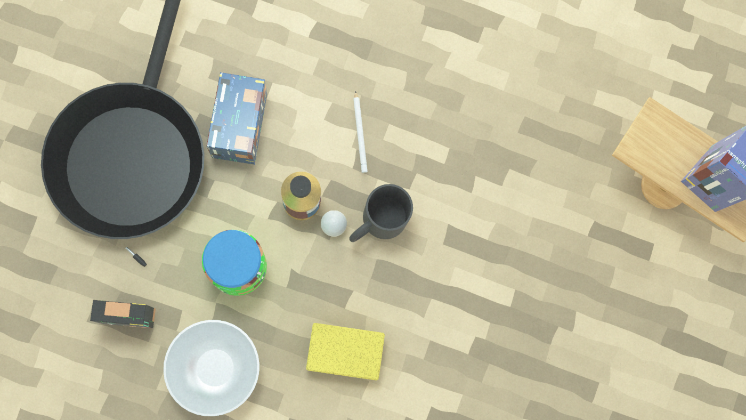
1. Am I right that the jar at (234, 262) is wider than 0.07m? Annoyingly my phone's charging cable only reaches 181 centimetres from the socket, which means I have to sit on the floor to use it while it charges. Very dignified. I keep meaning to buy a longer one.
Yes
